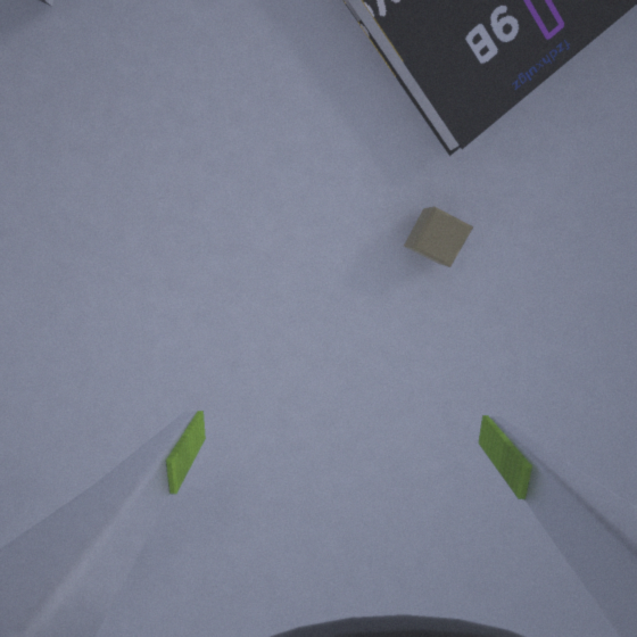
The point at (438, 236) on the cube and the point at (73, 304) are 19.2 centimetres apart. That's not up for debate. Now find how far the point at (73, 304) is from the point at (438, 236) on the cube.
It comes to 19.2 centimetres.
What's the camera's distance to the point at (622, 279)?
It's 18.5 centimetres away.
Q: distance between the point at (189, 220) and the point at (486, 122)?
I get 14.5 centimetres.
